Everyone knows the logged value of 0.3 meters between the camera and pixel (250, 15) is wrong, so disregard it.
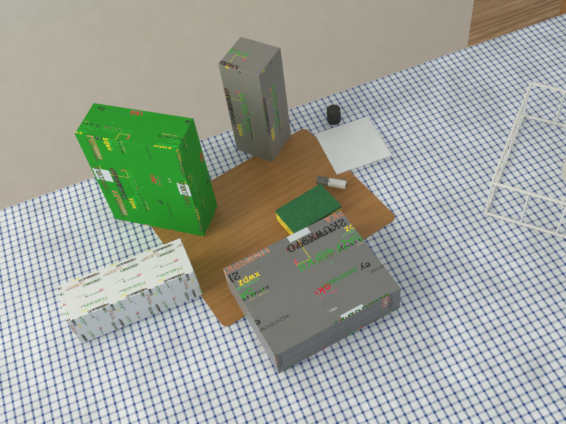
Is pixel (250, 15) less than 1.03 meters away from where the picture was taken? no
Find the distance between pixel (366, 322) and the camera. 1.024 meters
